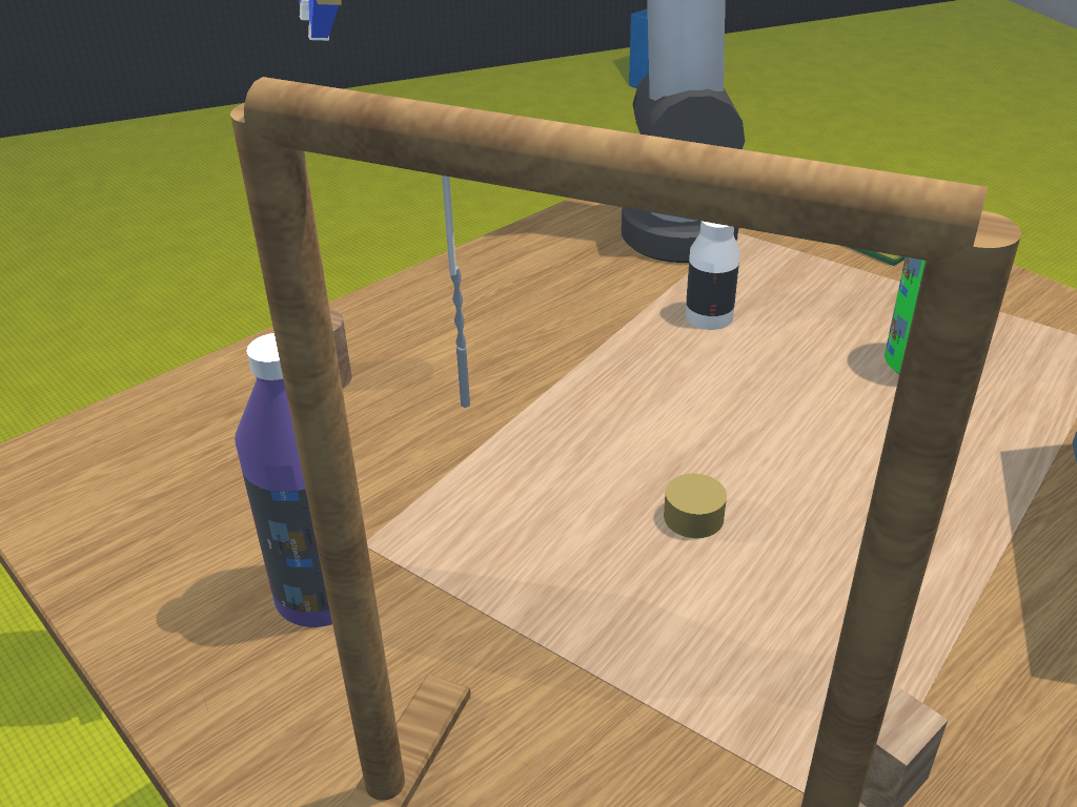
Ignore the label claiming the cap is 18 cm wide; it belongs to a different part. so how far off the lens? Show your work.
True size ≈ 4.3 cm
Edges: (665, 505), (725, 505)
Apparent size = 725 - 665 = 60 px
Focal length ≈ 1080 px
Depth = focal length × true size / apparent size = 1080 × 4.3 / 60 = 77.4 cm
